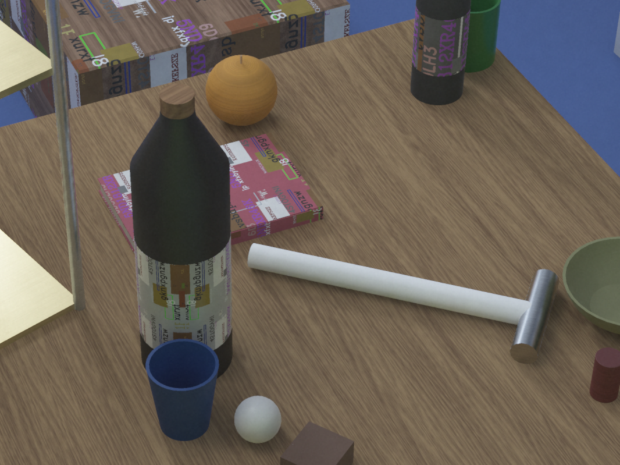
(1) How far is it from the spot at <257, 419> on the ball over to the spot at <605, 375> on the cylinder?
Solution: 33 centimetres.
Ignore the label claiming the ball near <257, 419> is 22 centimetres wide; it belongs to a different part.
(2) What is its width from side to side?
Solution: 4 centimetres.
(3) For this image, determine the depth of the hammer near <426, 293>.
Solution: 177 centimetres.
